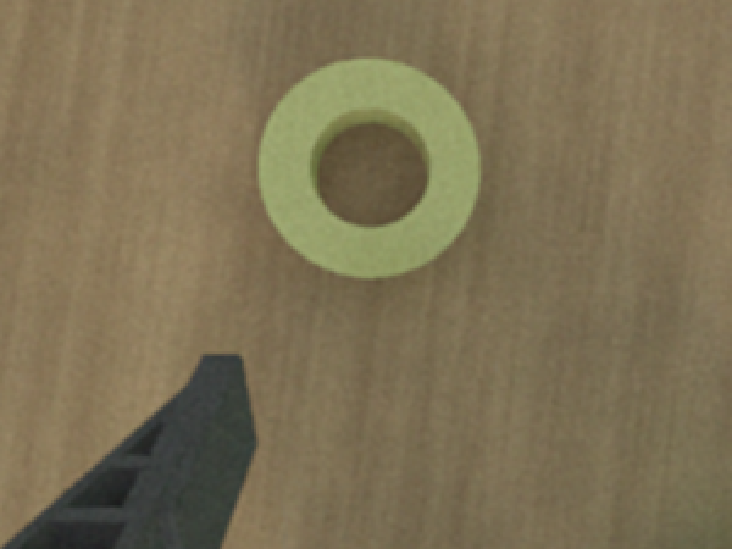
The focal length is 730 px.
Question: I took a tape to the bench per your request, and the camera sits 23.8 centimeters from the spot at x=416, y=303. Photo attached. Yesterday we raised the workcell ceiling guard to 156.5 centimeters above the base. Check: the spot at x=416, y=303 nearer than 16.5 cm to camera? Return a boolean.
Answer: False

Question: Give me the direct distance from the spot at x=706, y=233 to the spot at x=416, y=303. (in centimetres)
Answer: 10.2 cm

